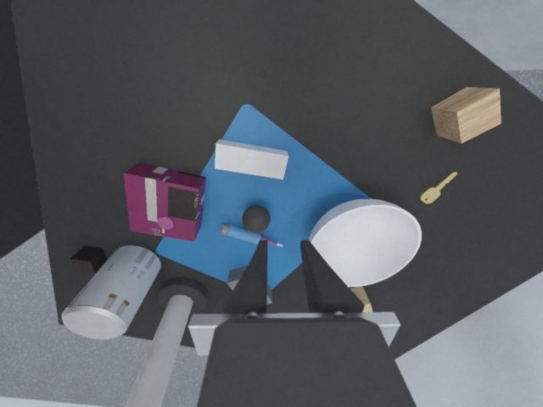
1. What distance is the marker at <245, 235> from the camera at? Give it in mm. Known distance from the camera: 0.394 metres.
394 mm
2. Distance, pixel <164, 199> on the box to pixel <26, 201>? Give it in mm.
720 mm
